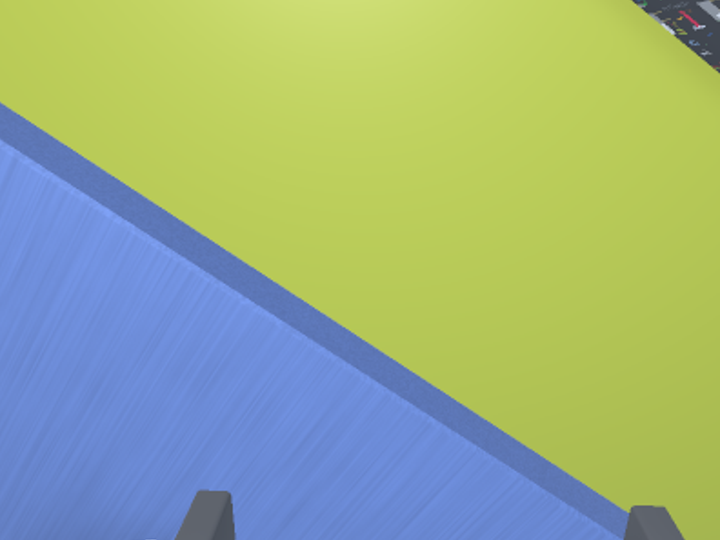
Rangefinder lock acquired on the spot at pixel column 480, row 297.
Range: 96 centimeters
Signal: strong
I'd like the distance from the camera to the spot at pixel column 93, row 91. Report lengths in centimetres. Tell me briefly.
Depth: 91.8 centimeters.
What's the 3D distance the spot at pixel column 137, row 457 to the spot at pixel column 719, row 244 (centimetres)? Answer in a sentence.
I get 92.8 centimeters.
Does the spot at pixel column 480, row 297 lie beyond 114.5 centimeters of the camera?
No
